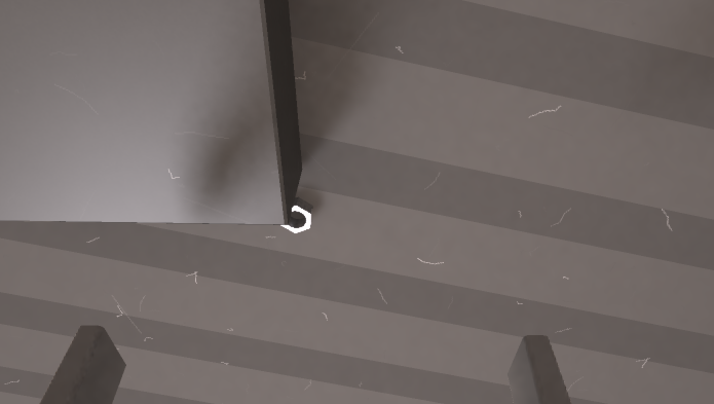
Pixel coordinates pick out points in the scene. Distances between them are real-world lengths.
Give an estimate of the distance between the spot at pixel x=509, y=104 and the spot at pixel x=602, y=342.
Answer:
10.8 cm
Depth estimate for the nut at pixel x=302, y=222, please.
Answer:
17 cm
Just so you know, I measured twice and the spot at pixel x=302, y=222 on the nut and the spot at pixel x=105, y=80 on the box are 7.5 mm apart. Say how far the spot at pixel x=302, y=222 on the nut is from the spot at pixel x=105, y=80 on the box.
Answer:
It looks closer to 7.5 cm, so I'd double-check that 7.5 mm.
